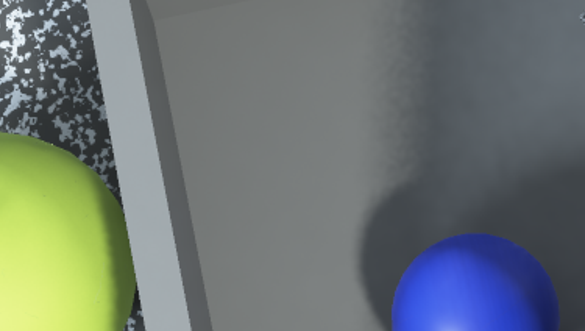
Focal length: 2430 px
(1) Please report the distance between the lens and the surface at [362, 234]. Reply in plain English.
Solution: It's roughly 630 millimetres from the lens.
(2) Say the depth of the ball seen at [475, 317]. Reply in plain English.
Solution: Somewhere near 580 millimetres.
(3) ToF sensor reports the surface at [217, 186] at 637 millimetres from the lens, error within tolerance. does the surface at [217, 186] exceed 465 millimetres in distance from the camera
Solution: yes
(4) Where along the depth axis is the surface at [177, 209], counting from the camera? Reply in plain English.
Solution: 588 millimetres.
